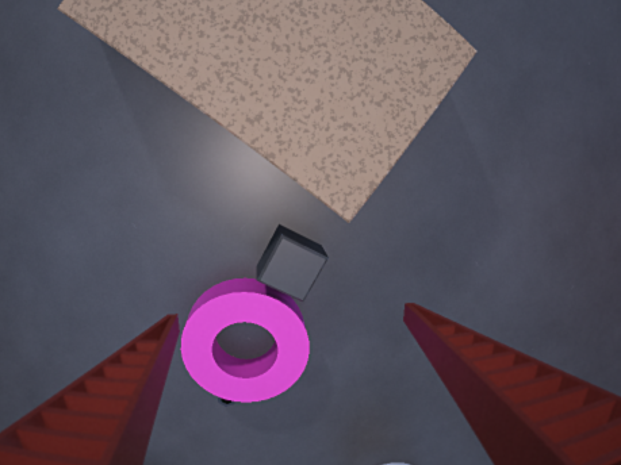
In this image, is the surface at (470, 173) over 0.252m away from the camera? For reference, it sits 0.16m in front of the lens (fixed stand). no
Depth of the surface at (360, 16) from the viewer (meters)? 0.109m
